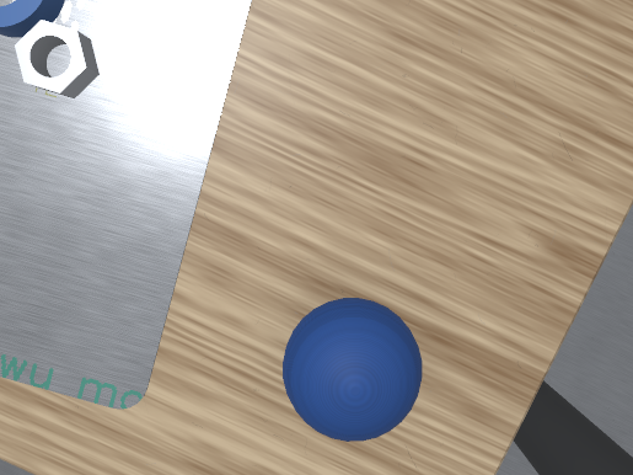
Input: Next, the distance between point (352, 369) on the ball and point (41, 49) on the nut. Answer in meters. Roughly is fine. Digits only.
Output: 0.22
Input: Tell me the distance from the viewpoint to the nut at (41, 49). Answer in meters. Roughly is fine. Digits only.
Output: 0.3
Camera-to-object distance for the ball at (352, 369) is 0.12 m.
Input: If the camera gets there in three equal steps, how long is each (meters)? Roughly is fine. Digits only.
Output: 0.04
